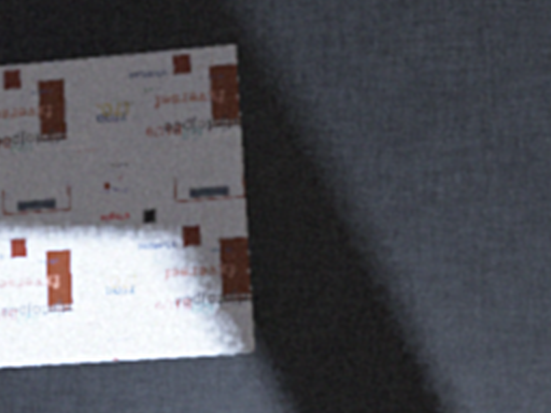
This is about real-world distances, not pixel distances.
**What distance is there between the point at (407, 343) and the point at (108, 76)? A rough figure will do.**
17 centimetres

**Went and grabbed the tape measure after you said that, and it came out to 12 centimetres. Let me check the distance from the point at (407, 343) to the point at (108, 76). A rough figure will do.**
12 centimetres

